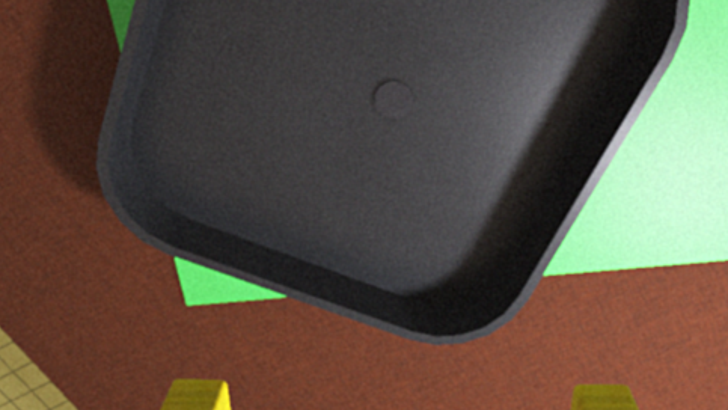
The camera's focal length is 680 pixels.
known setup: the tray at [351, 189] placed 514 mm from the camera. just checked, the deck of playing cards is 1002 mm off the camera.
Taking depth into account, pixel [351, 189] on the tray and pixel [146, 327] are 218 mm apart.
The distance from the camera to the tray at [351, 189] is 514 mm.
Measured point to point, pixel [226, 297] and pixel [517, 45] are 301 mm apart.
